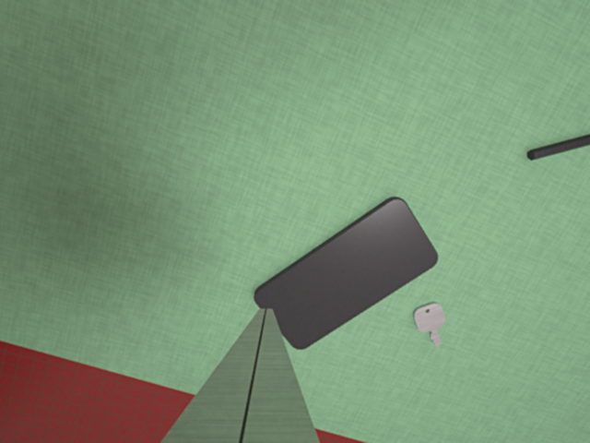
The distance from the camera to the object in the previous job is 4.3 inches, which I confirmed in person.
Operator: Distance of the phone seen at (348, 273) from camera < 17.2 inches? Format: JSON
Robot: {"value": true}
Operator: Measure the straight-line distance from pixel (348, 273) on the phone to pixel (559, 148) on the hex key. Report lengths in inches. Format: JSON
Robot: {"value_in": 8}
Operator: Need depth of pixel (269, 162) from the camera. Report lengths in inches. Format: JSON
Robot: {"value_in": 10}
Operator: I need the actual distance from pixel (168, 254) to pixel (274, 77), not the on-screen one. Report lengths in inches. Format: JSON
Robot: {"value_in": 6.8}
